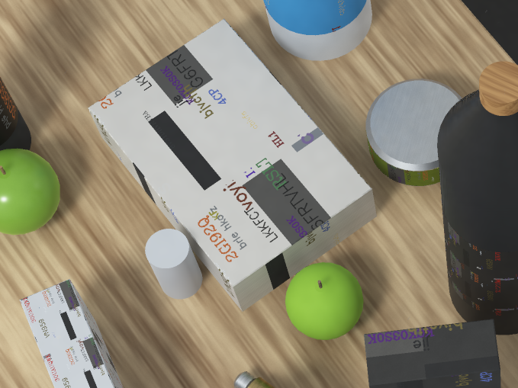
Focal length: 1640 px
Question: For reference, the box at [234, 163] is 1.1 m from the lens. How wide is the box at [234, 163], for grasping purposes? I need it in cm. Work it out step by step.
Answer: Depth ~ 110.0 cm (your figure)
Endpoints: (165, 215), (300, 107)
Size in pixels = sqrt((300 - 165)**2 + (215 - 107)**2) = 173 px
Physical size = depth * size in pixels / focal length = 110.0 * 173 / 1640 = 11.6 cm
